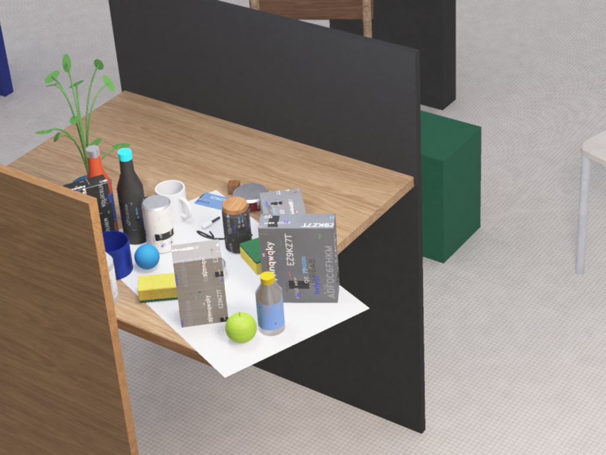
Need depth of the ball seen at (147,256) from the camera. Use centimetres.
315 cm

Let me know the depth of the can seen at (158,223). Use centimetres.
319 cm

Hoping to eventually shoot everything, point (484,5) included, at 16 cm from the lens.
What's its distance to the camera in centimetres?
614 cm

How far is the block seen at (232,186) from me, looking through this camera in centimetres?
342 cm

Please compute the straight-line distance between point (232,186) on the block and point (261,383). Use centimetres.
89 cm

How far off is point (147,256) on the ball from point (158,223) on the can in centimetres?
9 cm

